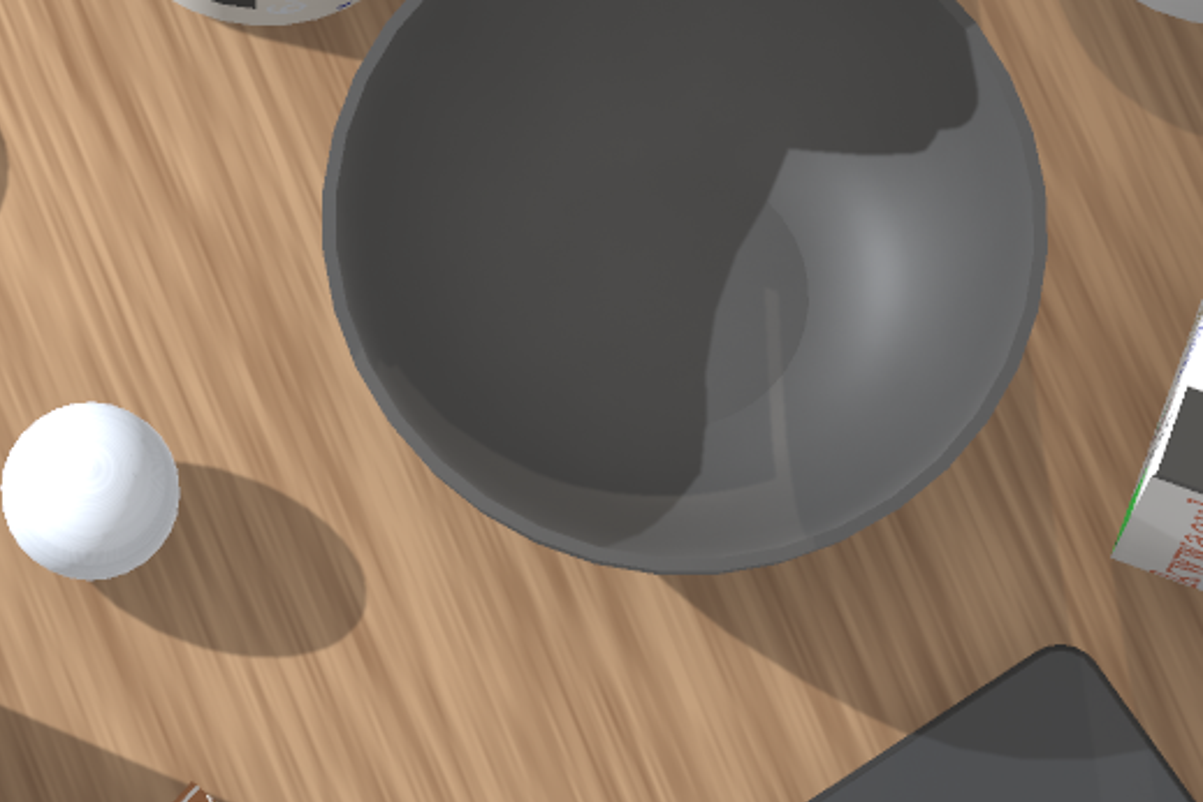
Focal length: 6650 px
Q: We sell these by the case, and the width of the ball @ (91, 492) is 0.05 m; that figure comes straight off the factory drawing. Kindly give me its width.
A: 0.05 m wide.
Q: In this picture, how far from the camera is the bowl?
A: That's 1.96 m.
